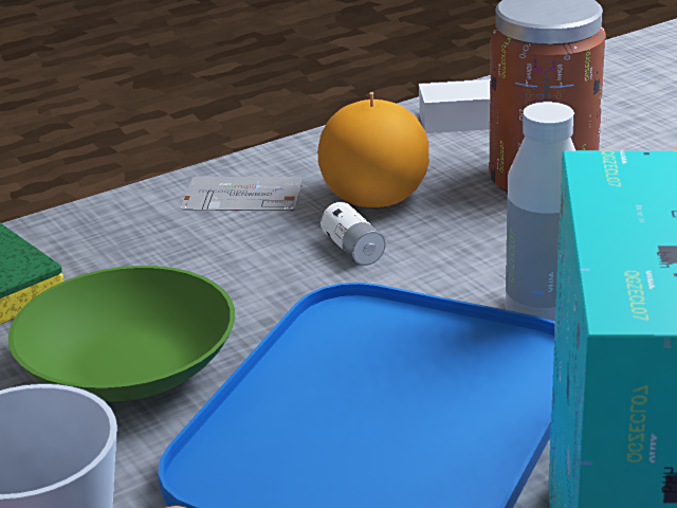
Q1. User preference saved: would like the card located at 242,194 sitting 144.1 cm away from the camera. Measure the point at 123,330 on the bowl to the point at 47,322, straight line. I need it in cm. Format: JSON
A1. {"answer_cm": 4.9}

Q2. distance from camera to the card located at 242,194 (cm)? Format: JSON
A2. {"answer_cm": 107.4}

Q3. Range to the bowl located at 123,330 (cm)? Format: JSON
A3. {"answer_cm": 90.8}

